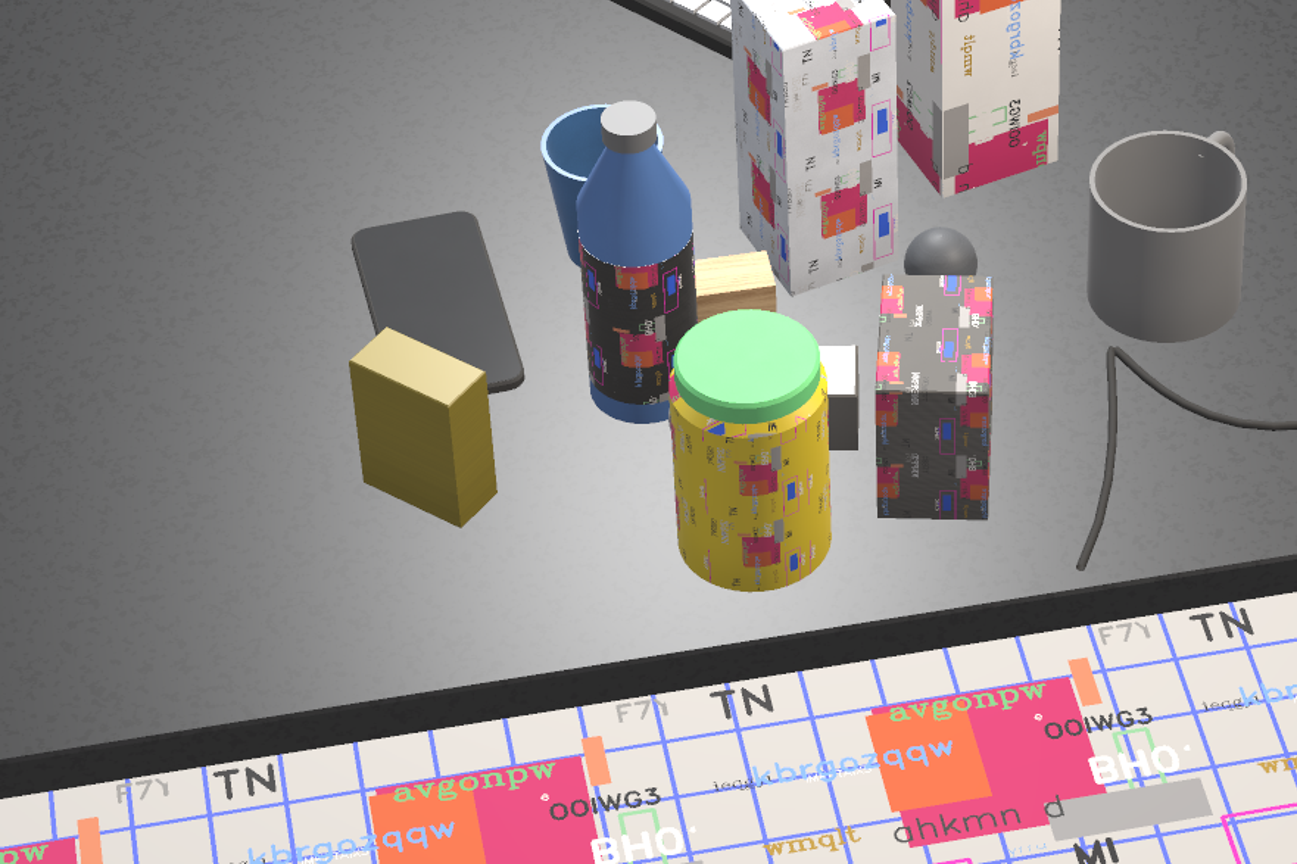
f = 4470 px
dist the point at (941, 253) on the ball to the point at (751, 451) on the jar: 0.27 m
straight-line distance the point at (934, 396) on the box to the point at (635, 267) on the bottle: 0.18 m
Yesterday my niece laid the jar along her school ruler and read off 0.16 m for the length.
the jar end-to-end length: 0.16 m
